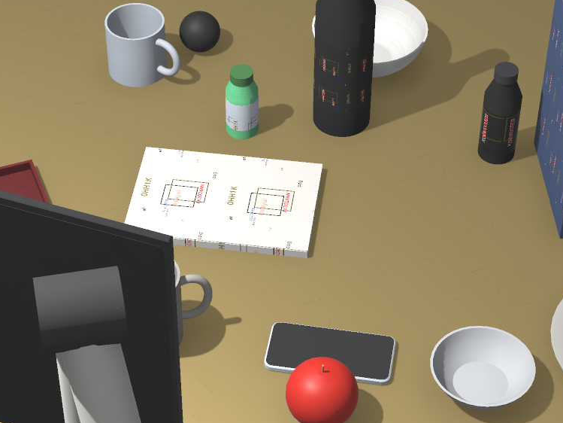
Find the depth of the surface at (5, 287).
1.55 m
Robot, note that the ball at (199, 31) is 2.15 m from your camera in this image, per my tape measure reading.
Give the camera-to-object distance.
2.15 m
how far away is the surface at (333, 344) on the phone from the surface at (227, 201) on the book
0.25 m
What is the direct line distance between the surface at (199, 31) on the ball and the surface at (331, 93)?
0.22 m
